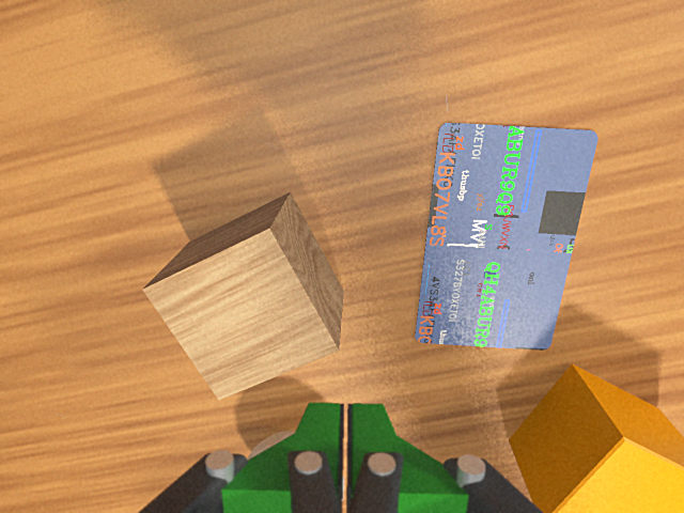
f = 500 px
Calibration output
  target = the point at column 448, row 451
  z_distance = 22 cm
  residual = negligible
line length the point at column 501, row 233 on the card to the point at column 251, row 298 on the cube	9.4 cm
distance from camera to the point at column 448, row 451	22 cm
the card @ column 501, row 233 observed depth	18.3 cm
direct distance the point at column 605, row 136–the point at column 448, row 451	14.3 cm
